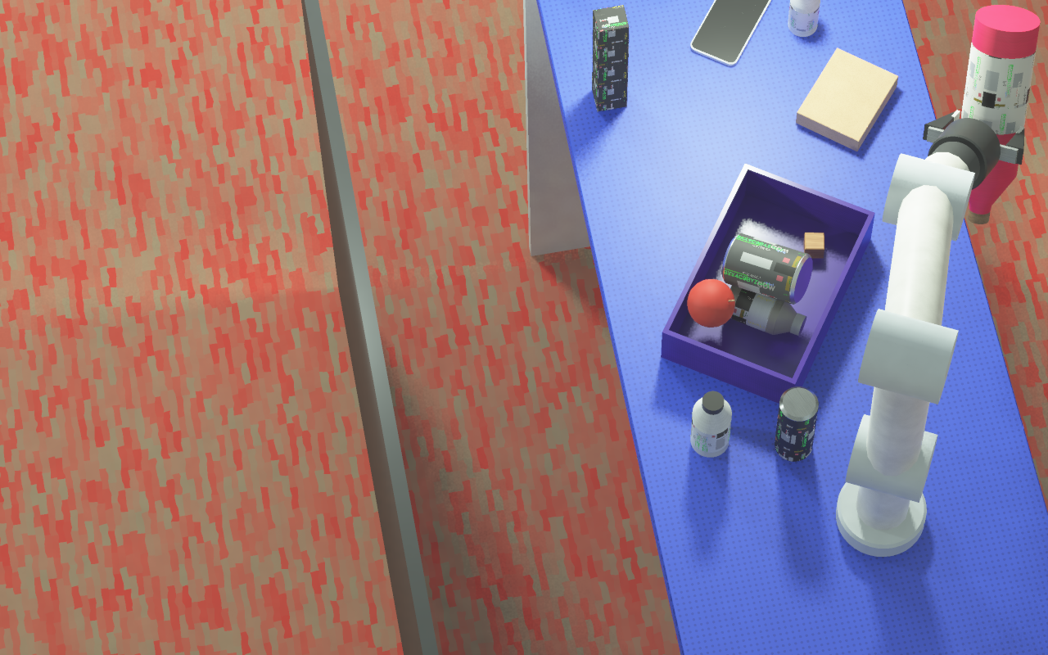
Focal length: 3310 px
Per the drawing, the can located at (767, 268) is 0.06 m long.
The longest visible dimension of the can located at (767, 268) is 0.06 m.
